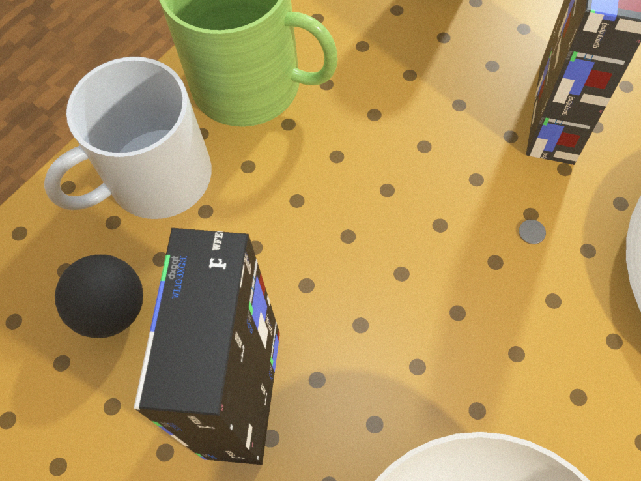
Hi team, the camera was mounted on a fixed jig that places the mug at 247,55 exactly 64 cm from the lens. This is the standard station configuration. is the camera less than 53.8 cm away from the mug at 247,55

No

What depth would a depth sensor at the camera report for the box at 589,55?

Relative to the camera, the box at 589,55 sits at a depth of 56.2 cm.

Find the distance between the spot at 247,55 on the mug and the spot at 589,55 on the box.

Between the spot at 247,55 on the mug and the spot at 589,55 on the box, the distance is 28.6 cm.

